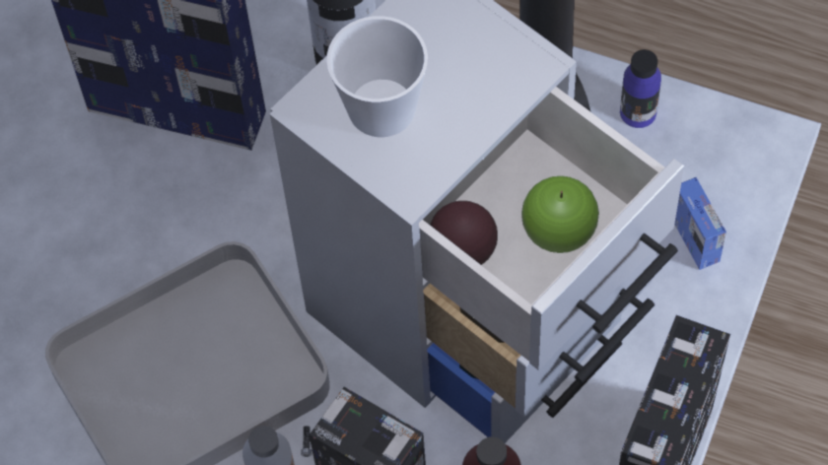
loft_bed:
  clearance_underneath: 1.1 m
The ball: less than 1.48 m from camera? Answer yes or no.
No
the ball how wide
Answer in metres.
Approximately 0.06 m
